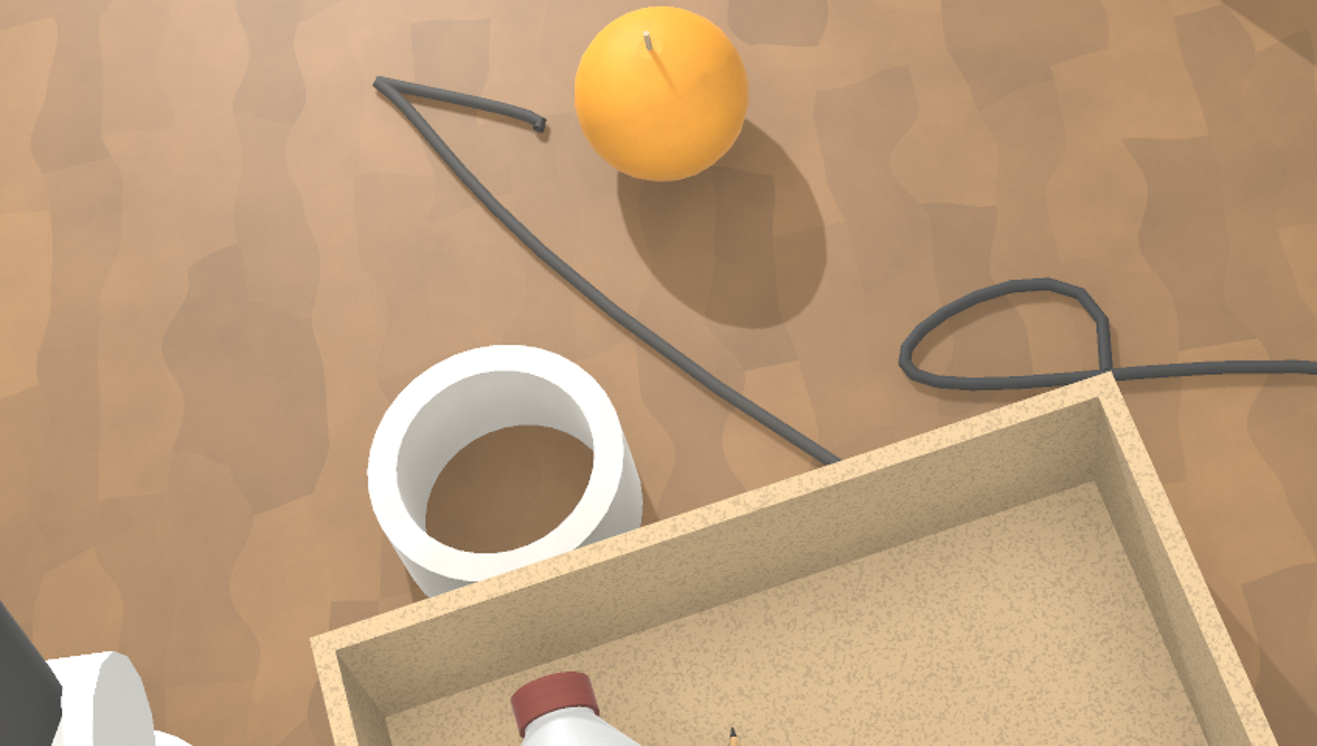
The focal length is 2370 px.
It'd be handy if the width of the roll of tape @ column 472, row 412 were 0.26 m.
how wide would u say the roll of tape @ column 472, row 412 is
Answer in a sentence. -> The width across the roll of tape @ column 472, row 412 works out to 0.097 m.
